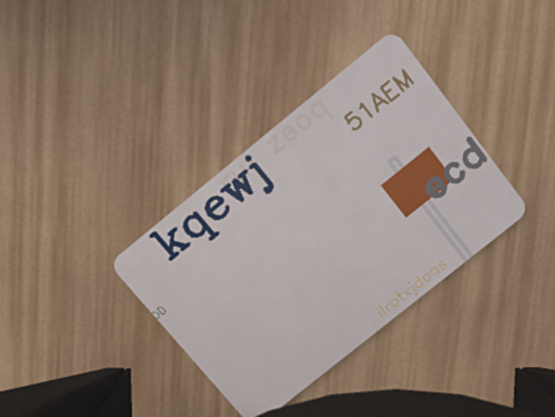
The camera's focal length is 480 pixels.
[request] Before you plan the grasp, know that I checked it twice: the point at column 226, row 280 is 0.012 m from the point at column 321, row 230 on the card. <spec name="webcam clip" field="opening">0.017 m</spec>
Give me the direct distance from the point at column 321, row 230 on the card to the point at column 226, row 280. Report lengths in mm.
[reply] 12
